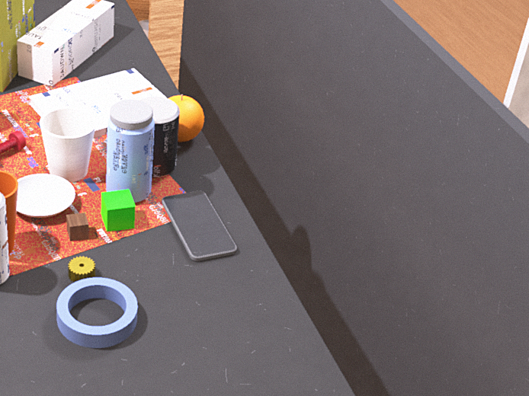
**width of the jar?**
0.07 m

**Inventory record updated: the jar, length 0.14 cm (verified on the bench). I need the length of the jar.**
I think there's been a mix-up: it looks like 0.14 m, not 0.14 cm.

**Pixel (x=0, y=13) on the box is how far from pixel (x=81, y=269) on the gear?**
0.52 m

